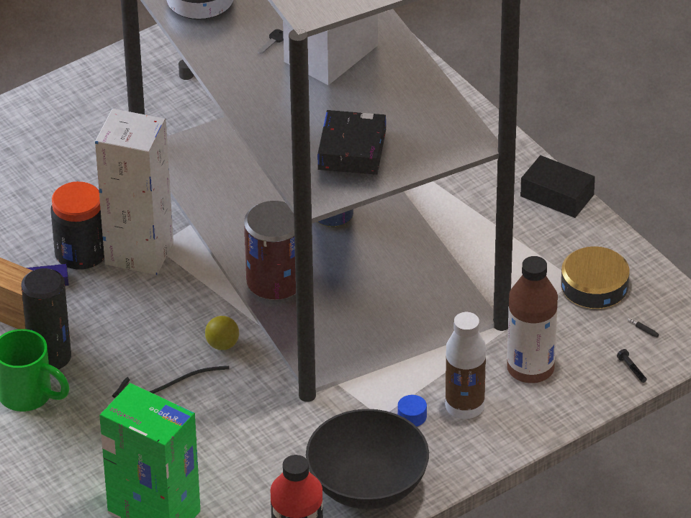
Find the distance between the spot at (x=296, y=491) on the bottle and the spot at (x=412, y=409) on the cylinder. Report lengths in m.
Just about 0.28 metres.

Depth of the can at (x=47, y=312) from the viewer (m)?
Close to 4.23 metres.

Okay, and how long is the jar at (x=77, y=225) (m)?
I make the jar at (x=77, y=225) about 0.11 metres.

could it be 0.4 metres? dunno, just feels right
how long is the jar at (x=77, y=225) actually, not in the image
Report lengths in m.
Maybe 0.11 metres.

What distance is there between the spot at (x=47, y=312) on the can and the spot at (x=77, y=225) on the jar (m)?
About 0.18 metres apart.

